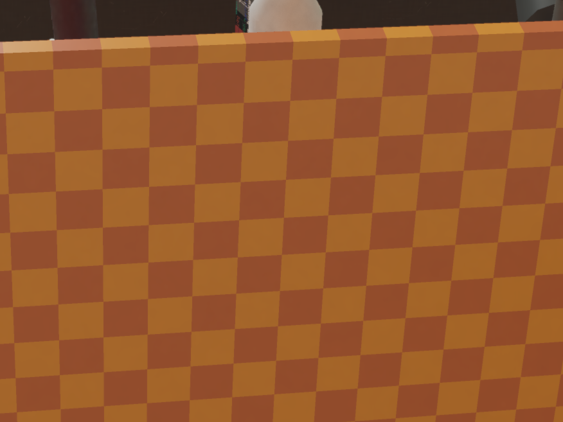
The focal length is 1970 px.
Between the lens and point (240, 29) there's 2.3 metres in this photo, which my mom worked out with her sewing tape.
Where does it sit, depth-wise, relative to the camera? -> 2.3 metres
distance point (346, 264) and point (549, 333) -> 0.21 metres
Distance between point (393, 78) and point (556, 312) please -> 0.3 metres
